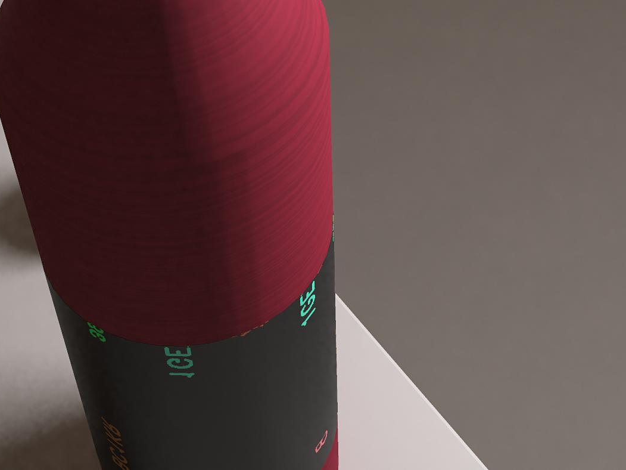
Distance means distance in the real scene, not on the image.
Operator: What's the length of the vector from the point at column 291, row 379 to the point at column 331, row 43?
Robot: About 47.3 inches.
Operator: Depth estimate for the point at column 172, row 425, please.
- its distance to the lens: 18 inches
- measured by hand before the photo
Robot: 18 inches.
